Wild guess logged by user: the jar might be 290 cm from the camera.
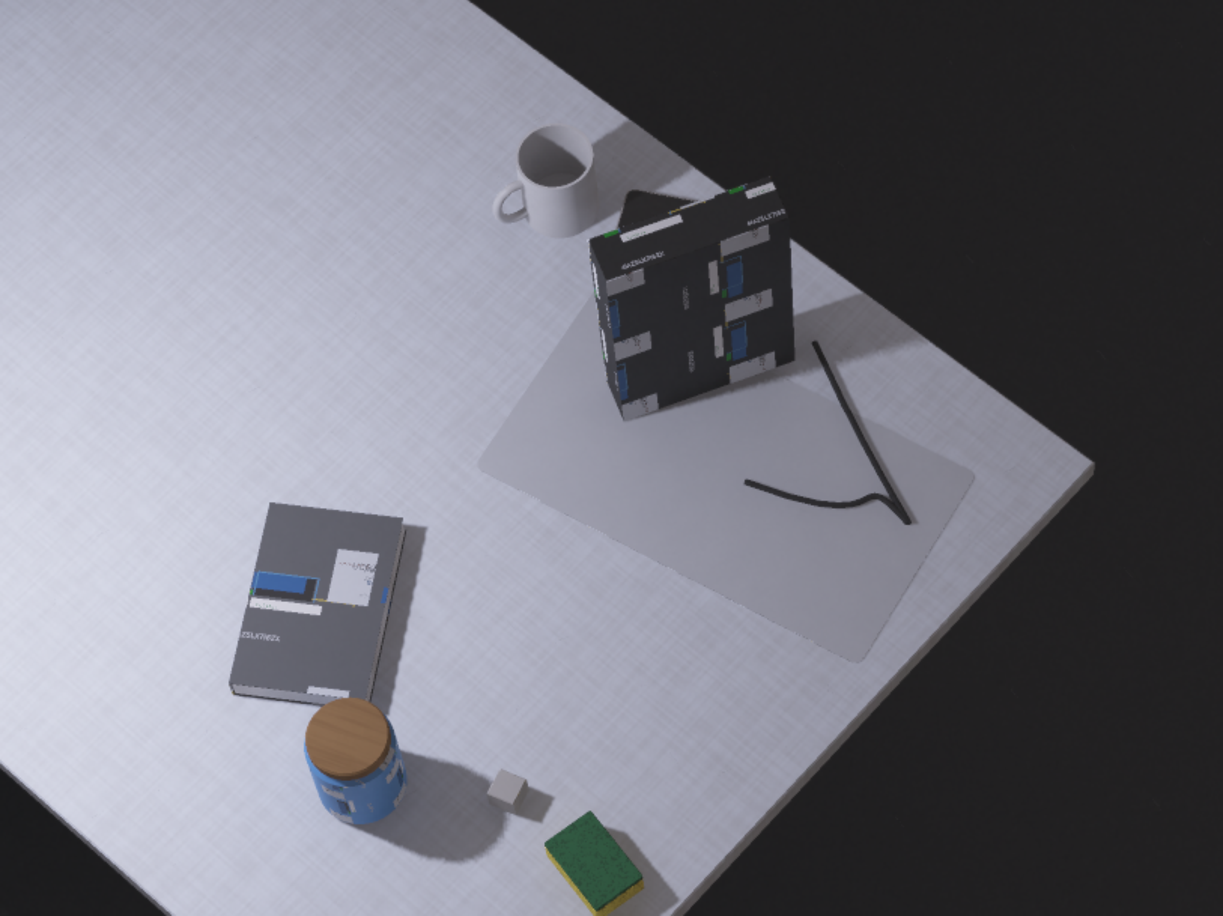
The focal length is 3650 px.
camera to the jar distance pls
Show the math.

Actual size ≈ 8.5 cm
Endpoints: (311, 775), (397, 746)
Apparent size = √((397 - 311)² + (775 - 746)²) = 91 px
Distance from the camera = focal length · actual size / apparent size = 3650 · 8.5 / 91 = 340.9 cm
